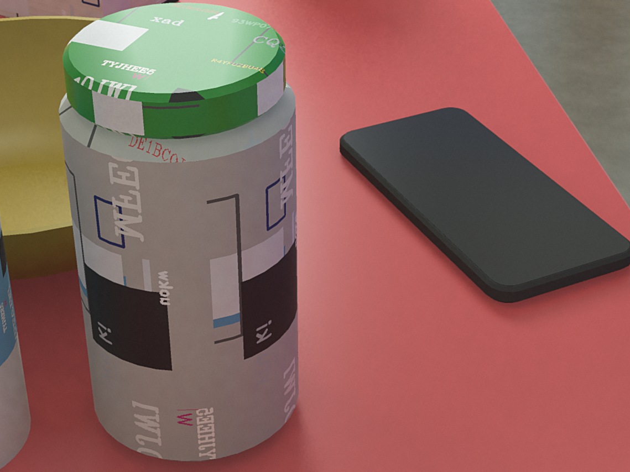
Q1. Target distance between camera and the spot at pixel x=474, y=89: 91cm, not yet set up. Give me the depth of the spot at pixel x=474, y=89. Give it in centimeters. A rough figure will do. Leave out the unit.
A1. 69

